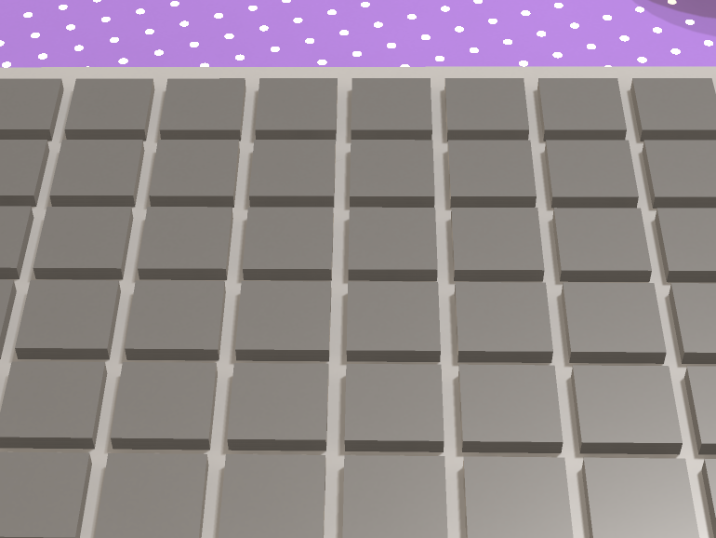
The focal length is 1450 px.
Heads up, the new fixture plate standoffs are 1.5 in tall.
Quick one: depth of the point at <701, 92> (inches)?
11.5
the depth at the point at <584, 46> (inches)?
13
